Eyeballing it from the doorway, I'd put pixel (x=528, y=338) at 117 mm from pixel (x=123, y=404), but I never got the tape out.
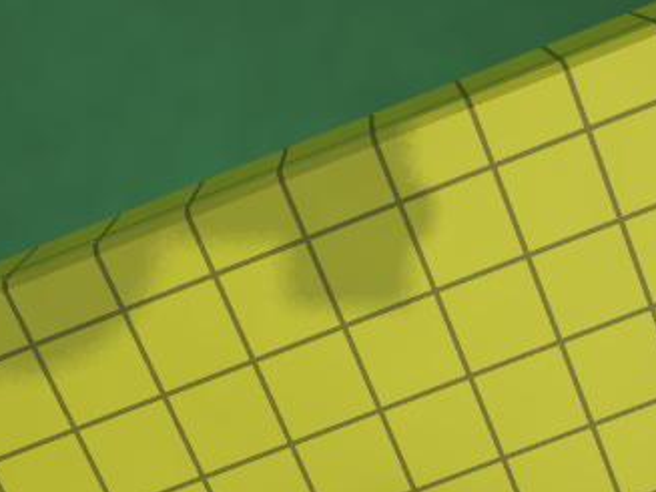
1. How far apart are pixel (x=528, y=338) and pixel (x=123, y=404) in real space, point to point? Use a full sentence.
Between pixel (x=528, y=338) and pixel (x=123, y=404), the distance is 93 mm.
